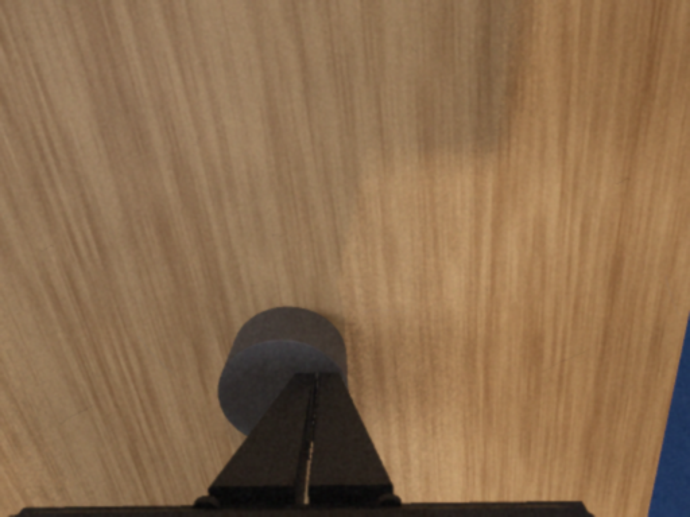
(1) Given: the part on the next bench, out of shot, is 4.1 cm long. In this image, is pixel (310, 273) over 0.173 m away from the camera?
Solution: Nope.
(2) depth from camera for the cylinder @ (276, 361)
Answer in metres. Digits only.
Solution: 0.133
